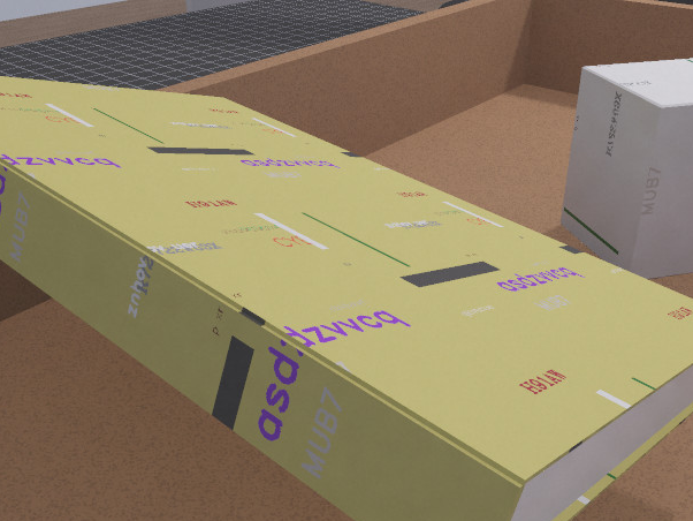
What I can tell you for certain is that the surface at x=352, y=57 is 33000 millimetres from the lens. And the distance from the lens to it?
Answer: It looks closer to 473 millimetres, so I'd double-check that 33000 millimetres.
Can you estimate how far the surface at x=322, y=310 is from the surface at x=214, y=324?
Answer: Looks like 22 millimetres.
